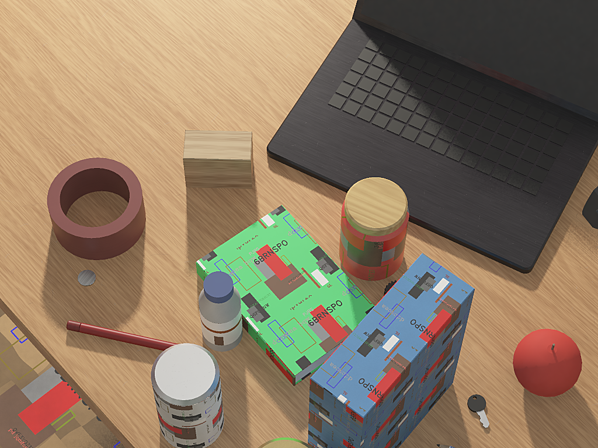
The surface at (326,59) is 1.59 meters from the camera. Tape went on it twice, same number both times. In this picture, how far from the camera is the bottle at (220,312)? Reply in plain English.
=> Seen from the camera, the bottle at (220,312) lies at a depth of 1.35 meters.
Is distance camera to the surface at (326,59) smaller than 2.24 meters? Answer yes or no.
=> Yes
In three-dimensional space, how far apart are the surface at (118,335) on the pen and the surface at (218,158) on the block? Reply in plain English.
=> The segment joining the surface at (118,335) on the pen and the surface at (218,158) on the block has a length of 0.2 meters.
